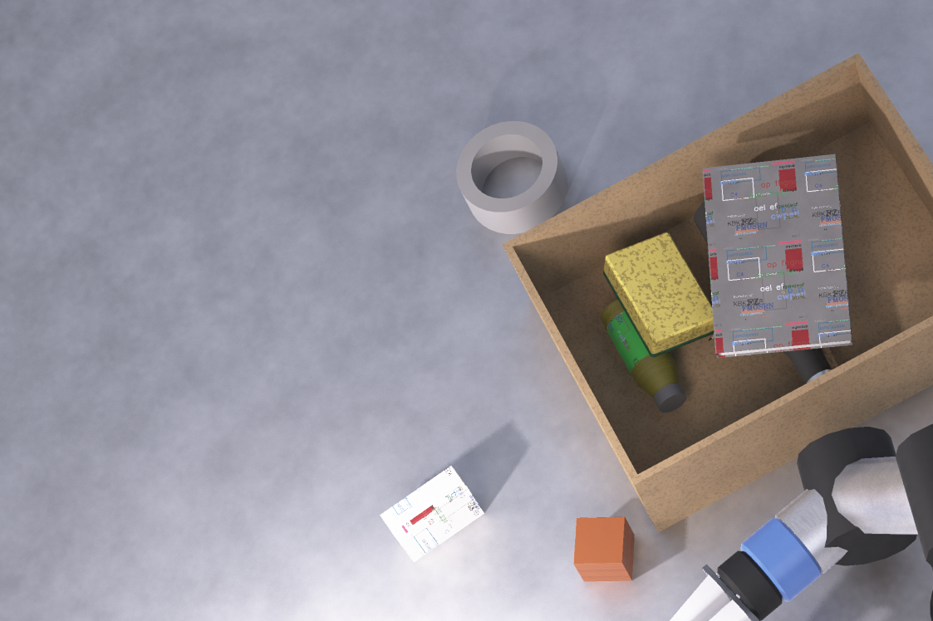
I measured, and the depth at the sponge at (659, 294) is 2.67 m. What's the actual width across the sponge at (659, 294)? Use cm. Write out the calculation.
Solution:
Distance: about 267.0 cm (as stated)
Edges: (626, 313), (693, 275)
Apparent size = sqrt((693 - 626)^2 + (313 - 275)^2) = 77 px
Focal length: about 2710 px
Physical size = distance * apparent size / focal length = 267.0 * 77 / 2710 = 7.6 cm
